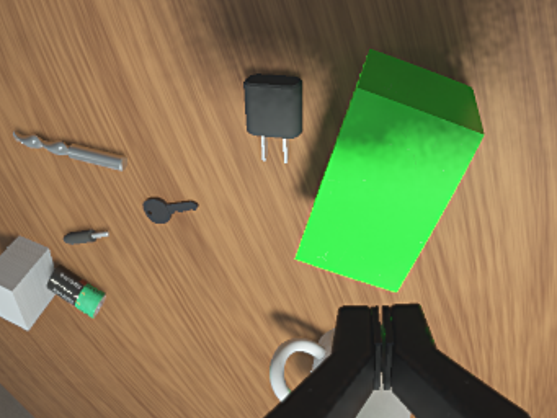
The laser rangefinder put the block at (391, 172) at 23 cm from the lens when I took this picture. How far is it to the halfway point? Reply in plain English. It works out to 11.5 cm.
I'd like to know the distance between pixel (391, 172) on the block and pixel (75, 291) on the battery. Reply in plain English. A string stretched from pixel (391, 172) on the block to pixel (75, 291) on the battery would measure 34.7 cm.
